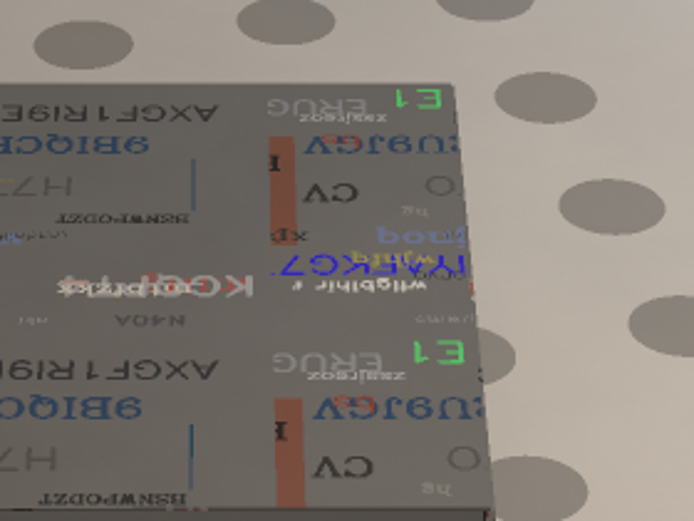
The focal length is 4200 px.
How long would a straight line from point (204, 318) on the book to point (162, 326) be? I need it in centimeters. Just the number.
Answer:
1.1
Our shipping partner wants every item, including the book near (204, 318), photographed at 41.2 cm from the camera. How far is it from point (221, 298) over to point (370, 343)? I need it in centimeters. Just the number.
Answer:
4.1
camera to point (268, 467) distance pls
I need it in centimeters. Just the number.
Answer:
96.4
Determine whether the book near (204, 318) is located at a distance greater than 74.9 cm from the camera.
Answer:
Yes
